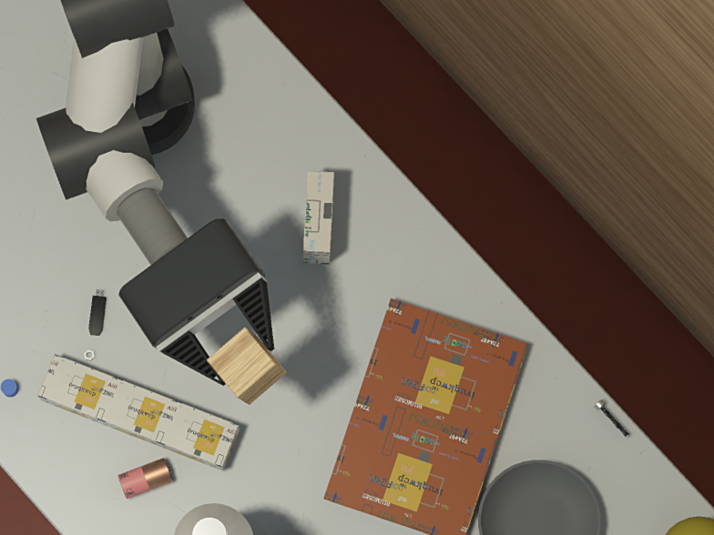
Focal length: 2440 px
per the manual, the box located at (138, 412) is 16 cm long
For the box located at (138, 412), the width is 4 cm.
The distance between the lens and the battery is 195 cm.
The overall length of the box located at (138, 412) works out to 16 cm.
